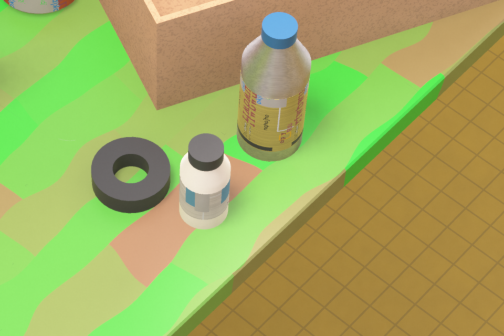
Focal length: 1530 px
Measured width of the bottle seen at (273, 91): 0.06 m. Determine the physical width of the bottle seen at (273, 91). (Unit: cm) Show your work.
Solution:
Real span: about 6.0 cm (as stated)
Answer: 6.0 cm
